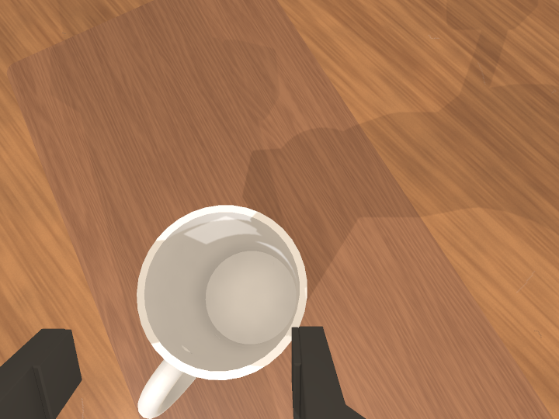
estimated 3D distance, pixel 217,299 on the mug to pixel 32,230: 6in
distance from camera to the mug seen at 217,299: 10in
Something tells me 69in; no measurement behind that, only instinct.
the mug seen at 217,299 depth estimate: 10in
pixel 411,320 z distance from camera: 10in
